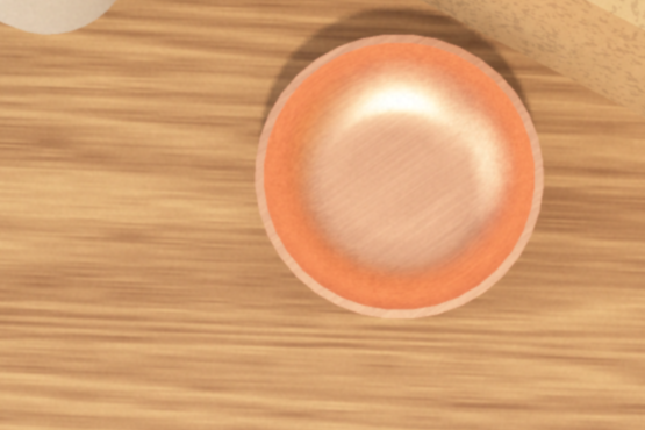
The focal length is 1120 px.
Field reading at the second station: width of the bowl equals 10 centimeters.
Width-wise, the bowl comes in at 10 centimeters.
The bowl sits 41 centimeters from the camera.
